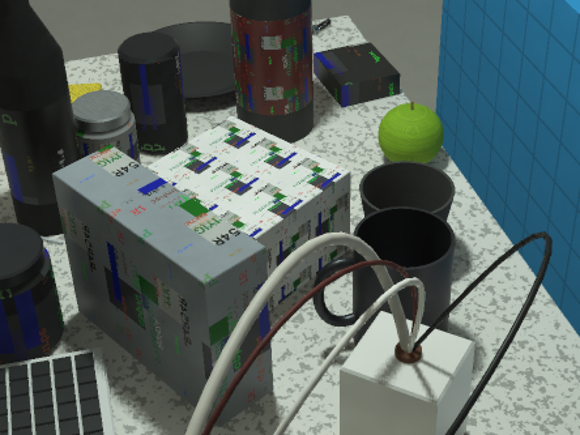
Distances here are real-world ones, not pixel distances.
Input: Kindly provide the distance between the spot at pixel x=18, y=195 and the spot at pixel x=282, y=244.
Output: 28.8 cm
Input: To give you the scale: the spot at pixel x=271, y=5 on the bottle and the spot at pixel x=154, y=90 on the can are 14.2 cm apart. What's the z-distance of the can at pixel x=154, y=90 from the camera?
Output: 109.5 cm
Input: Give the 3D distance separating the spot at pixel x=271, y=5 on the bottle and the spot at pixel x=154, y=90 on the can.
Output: 14.2 cm
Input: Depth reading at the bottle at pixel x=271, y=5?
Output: 105.6 cm
